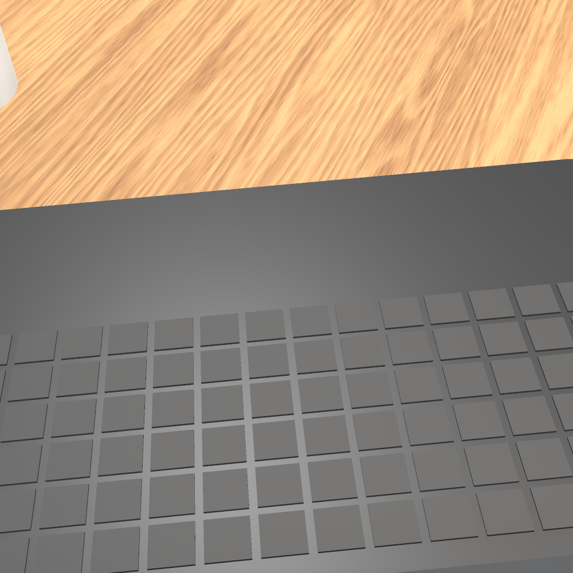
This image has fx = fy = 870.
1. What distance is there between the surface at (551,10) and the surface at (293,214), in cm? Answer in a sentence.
It comes to 26 cm.
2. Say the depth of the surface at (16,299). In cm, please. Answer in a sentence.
It's about 37.8 cm away.
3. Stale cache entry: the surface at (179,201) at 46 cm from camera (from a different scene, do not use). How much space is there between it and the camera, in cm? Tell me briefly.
41.9 cm or so.
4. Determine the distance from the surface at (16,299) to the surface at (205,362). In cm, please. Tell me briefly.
About 9.4 cm.
